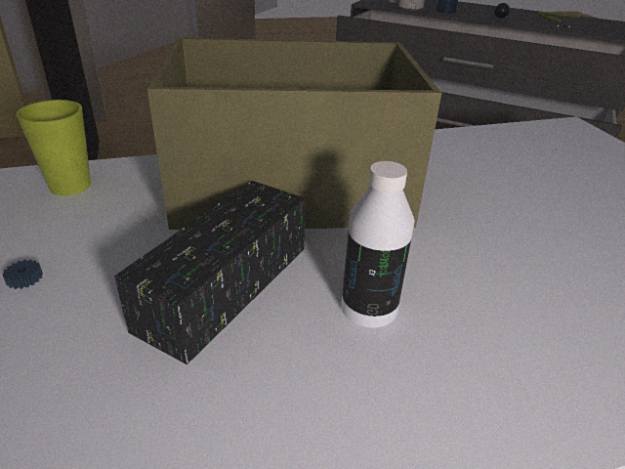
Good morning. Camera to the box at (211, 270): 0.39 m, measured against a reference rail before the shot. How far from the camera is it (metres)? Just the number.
0.39
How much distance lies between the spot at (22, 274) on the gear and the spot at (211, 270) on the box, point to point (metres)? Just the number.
0.199
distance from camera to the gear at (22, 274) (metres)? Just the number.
0.458
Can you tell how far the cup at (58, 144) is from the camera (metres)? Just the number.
0.548
